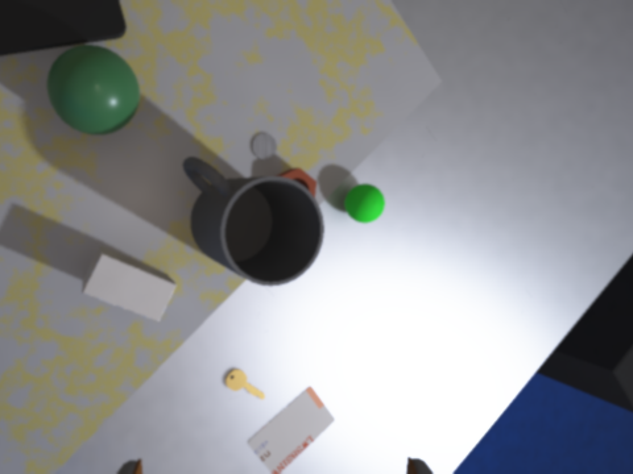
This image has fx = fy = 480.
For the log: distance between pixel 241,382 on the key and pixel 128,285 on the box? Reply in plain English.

I get 16.5 centimetres.

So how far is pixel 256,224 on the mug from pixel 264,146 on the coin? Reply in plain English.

It's about 7.5 centimetres.

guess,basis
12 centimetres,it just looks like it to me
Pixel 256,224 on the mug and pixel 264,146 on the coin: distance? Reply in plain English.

They're about 7.5 centimetres apart.

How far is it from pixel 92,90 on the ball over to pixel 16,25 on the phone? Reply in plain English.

Just about 9.5 centimetres.

